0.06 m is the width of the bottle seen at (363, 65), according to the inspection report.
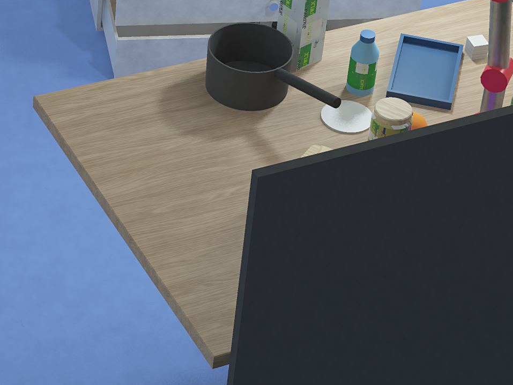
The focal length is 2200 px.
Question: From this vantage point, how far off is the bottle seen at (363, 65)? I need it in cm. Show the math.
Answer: Actual size ≈ 6.0 cm (from the question)
Edge pixels: (349, 60), (377, 64)
Size in pixels = sqrt((377 - 349)^2 + (64 - 60)^2) = 28 px
Distance from the camera = focal length * actual size / size in pixels = 2200 * 6.0 / 28 = 471.4 cm
